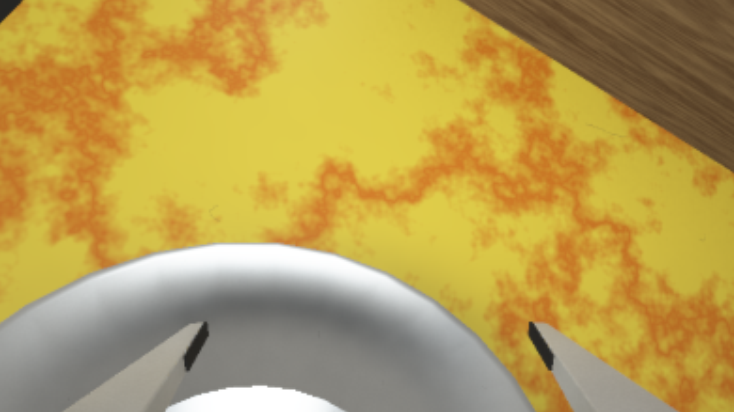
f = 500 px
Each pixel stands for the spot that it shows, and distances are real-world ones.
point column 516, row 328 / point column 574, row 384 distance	99 millimetres
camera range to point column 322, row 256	181 millimetres
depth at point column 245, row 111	215 millimetres
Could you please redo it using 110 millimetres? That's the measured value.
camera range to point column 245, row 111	110 millimetres
